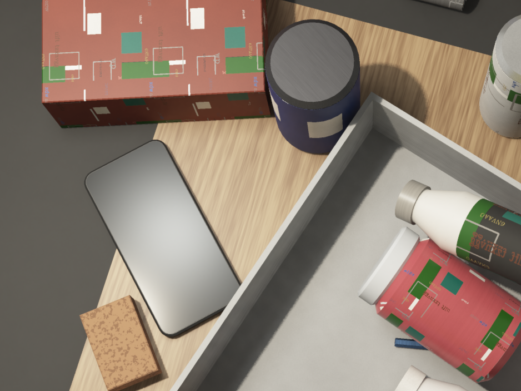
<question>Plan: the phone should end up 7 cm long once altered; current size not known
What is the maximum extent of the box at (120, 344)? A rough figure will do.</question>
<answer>6 cm.</answer>
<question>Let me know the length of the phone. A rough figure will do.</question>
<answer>14 cm.</answer>
